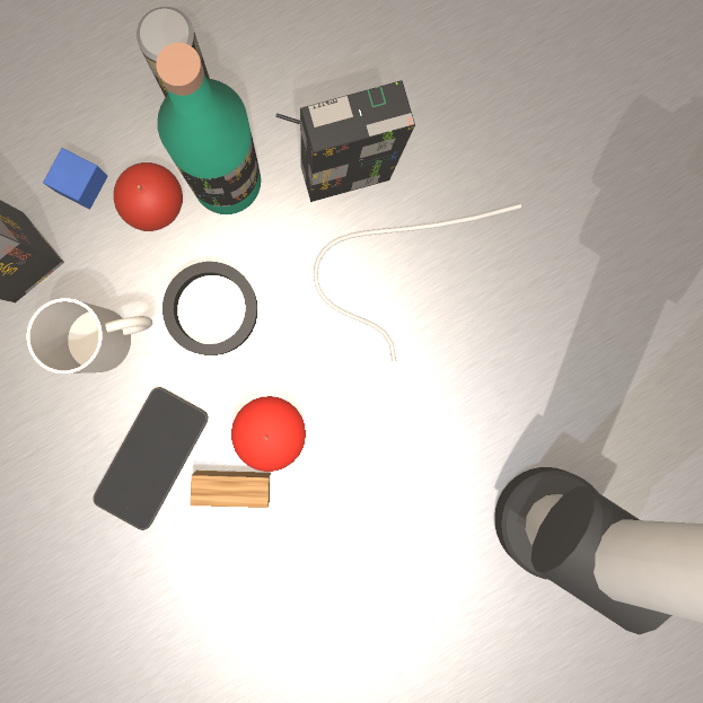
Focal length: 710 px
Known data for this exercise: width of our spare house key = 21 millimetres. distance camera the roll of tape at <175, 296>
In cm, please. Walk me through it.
True size: about 10.0 cm
Endpoints: (163, 308), (257, 308)
Size in pixels = 257 - 163 = 94 px
Distance from the camera = focal length * true size / size in pixels = 710 * 10.0 / 94 = 75.5 cm
